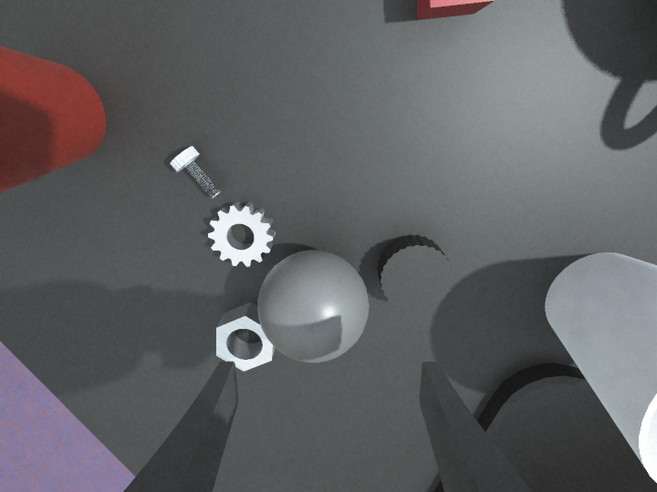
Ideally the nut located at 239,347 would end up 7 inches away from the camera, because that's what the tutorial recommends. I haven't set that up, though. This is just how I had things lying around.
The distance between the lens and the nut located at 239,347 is 9 inches.
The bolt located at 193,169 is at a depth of 8 inches.
